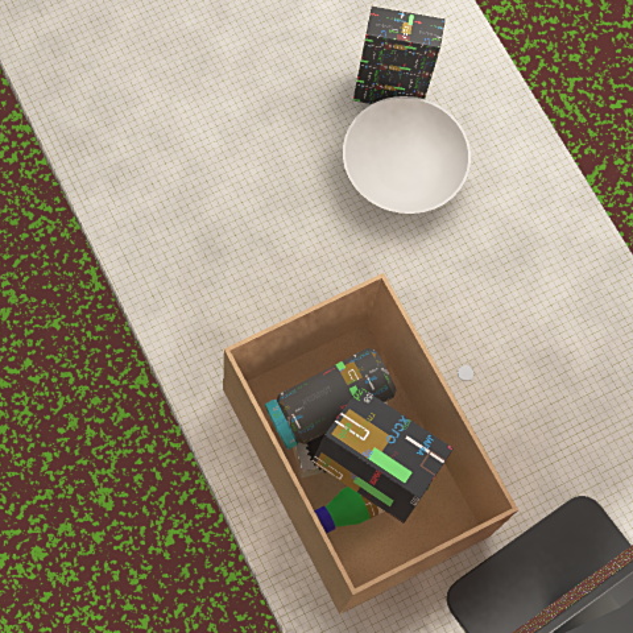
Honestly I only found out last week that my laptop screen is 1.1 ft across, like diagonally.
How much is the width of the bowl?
0.5 ft

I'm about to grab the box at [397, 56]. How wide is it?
0.3 ft

